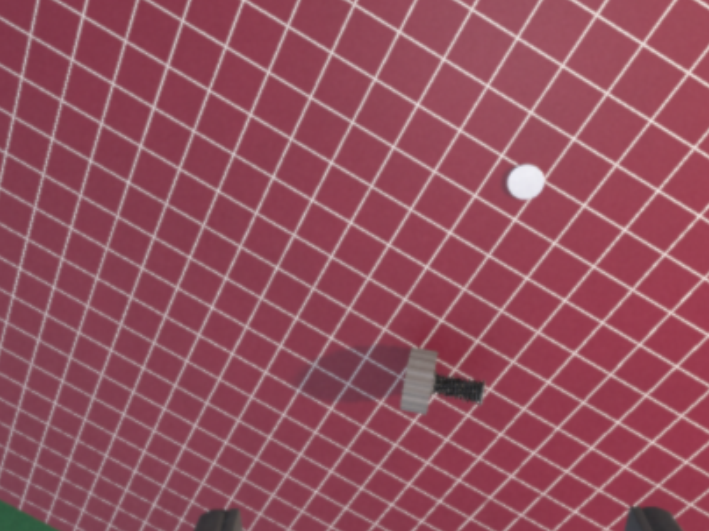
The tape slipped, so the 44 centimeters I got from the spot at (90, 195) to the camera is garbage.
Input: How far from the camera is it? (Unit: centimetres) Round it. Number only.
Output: 40
